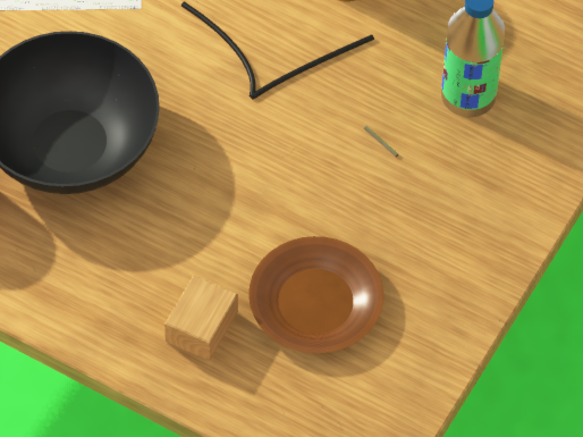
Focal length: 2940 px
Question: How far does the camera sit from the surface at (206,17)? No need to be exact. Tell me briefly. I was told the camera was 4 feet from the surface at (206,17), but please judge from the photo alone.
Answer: 11 feet.

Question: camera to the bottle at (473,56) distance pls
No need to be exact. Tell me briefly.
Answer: That's 10 feet.

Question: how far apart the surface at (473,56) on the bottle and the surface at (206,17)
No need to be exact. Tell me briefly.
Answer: Roughly 1 foot in a straight line.

